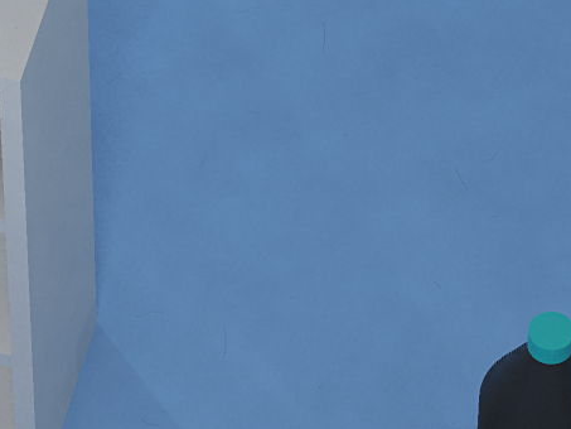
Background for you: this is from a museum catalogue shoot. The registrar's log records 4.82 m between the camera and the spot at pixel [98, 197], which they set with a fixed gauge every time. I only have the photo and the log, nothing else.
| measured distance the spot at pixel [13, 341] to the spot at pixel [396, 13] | 0.57 m |
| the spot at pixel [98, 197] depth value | 4.82 m |
